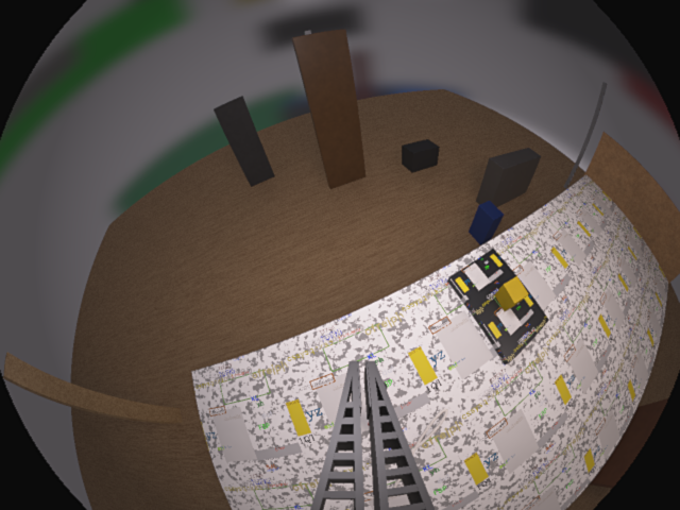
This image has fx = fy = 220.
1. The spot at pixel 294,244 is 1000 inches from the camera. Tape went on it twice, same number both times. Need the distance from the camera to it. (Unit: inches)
It looks closer to 72 inches, so I'd double-check that 1000 inches.
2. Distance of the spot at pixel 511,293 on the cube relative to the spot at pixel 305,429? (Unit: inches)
approximately 18.8 inches
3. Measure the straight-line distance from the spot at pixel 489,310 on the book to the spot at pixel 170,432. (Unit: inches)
approximately 84.9 inches
